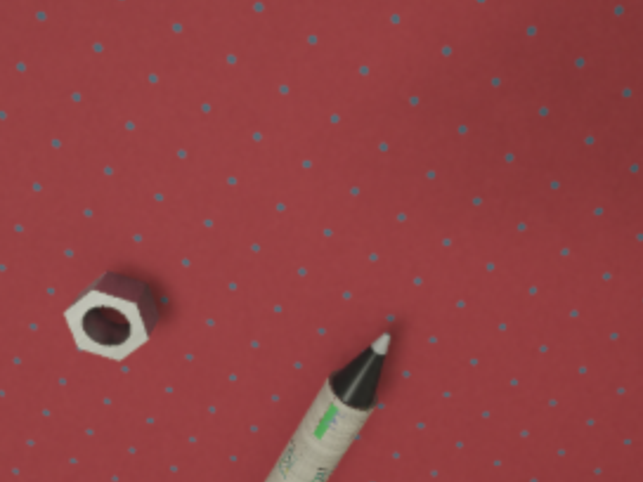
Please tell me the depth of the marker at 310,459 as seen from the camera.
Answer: around 7.7 inches
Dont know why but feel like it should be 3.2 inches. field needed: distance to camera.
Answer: around 7.7 inches
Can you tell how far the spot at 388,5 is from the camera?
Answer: around 5.9 inches
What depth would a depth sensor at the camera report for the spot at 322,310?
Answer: around 7.5 inches
